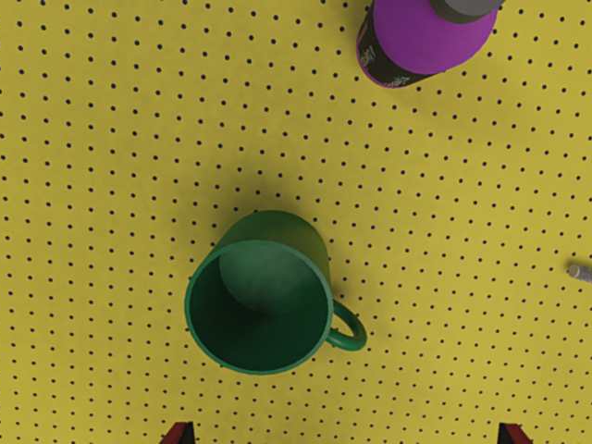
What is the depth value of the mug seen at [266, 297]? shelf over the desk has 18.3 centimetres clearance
32.1 centimetres
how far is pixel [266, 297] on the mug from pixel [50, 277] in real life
17.1 centimetres
